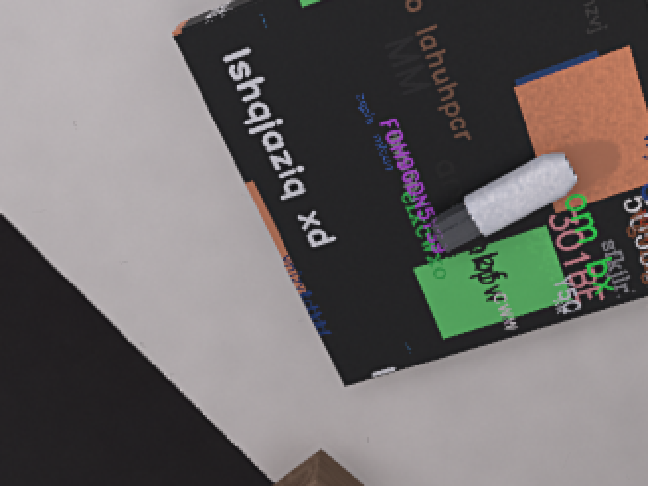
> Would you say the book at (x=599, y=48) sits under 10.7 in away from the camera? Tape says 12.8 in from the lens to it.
Nope
